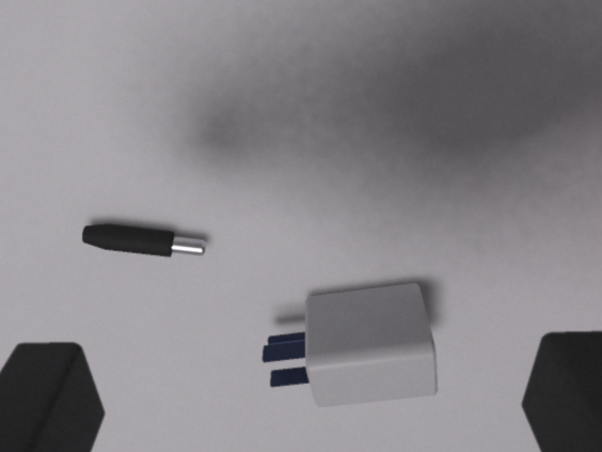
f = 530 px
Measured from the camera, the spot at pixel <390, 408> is 22.8 cm away.
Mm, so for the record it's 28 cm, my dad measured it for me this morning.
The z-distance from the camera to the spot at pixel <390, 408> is 28 cm.
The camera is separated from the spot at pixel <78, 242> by 22 cm.
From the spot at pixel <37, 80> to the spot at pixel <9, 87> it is 1.1 cm.
